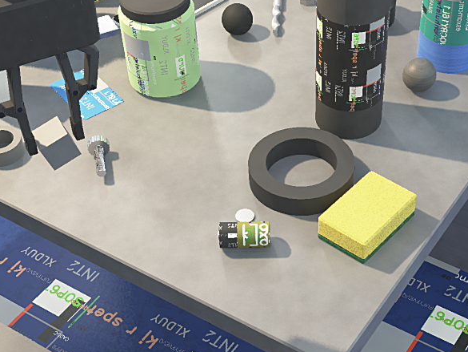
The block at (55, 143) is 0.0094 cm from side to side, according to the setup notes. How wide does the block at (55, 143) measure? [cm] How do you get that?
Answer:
0.0094 cm can't be right, so I'll go by the picture.
Distance from the camera ≈ 78.0 cm
Edge pixels: (41, 152), (69, 134)
Apparent span = √((69 − 41)² + (152 − 134)²) = 33 px
Focal length ≈ 930 px
True span = distance from the camera × apparent span ÷ focal length = 78.0 × 33 ÷ 930 = 2.8 cm
